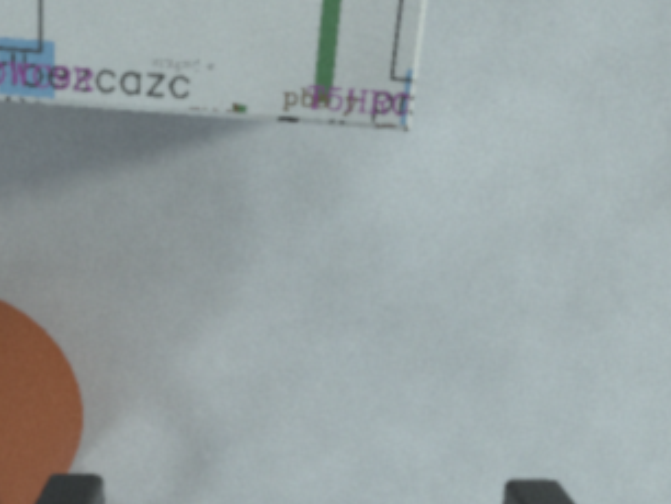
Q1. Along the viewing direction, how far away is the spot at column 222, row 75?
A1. 95mm

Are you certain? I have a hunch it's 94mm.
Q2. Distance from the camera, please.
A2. 95mm

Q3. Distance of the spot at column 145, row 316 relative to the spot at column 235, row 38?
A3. 125mm

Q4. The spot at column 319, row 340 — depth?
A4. 210mm

